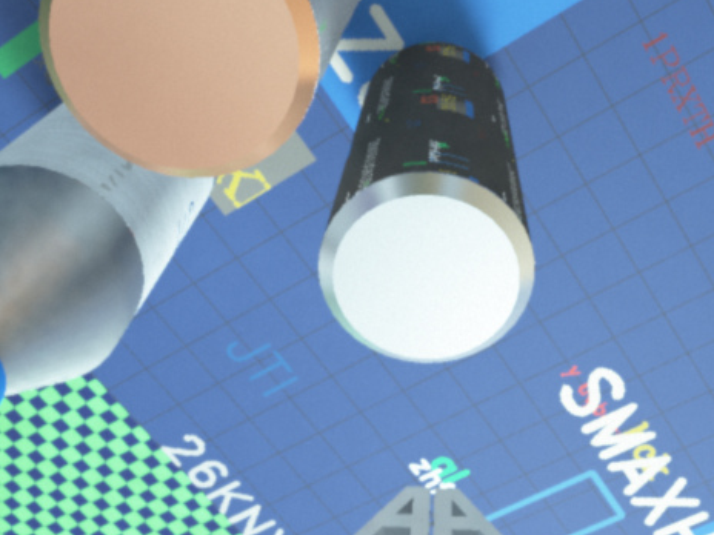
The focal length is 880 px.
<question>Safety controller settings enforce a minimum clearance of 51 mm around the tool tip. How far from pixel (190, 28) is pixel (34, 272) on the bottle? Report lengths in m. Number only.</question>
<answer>0.073</answer>
